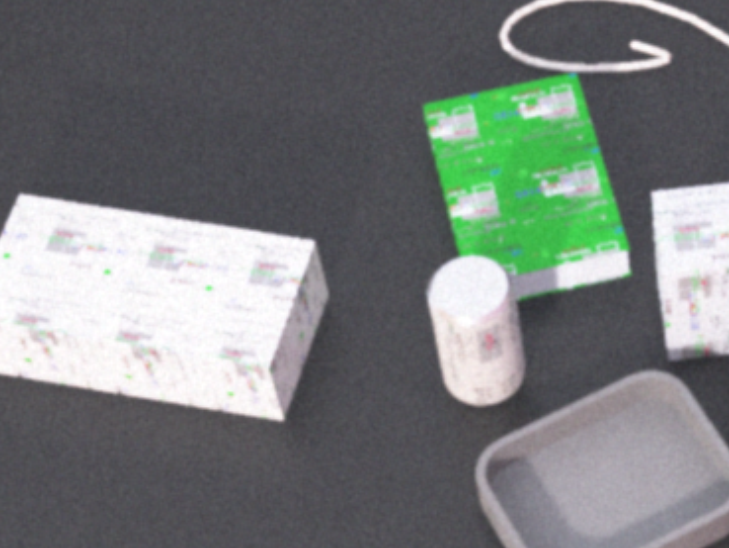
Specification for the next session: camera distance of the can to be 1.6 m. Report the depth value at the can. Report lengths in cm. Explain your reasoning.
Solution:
Real size ≈ 6.4 cm
Endpoints: (437, 336), (519, 323)
Apparent size = sqrt((519 - 437)^2 + (336 - 323)^2) = 83 px
Focal length ≈ 2580 px
Distance = focal length * real size / apparent size = 2580 * 6.4 / 83 = 198.9 cm
